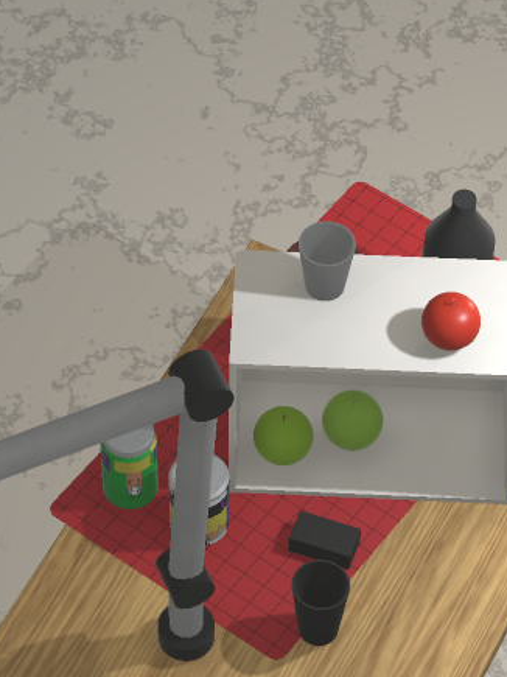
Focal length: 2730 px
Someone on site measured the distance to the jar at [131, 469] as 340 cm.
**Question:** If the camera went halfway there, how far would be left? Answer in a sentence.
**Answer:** That comes to 170 cm.

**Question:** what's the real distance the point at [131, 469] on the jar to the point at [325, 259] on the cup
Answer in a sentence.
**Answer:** I get 36 cm.

